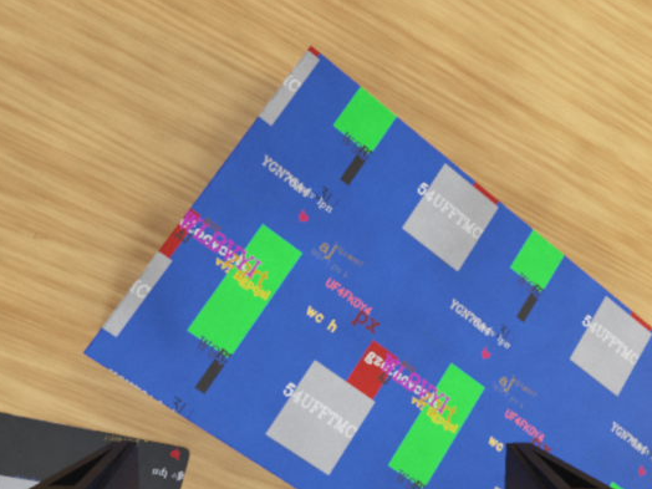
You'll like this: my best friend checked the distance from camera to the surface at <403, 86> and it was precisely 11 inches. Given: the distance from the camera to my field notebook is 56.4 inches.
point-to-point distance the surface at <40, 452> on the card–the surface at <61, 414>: 0.6 inches
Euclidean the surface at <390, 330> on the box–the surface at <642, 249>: 7 inches
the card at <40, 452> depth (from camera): 9 inches
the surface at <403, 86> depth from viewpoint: 11 inches
